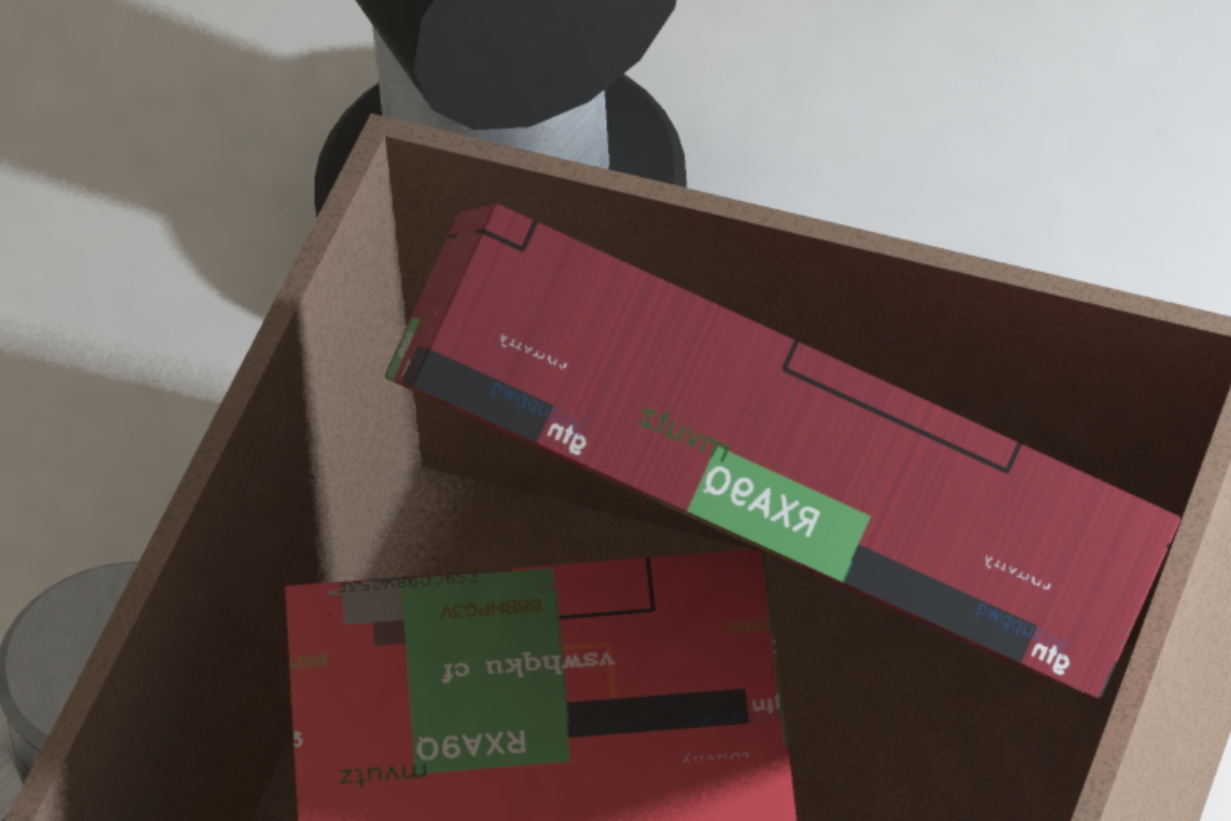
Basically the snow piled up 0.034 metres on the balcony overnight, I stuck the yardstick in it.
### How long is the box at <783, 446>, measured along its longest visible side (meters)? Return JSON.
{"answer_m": 0.23}

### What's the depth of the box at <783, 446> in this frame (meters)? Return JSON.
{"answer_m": 1.52}

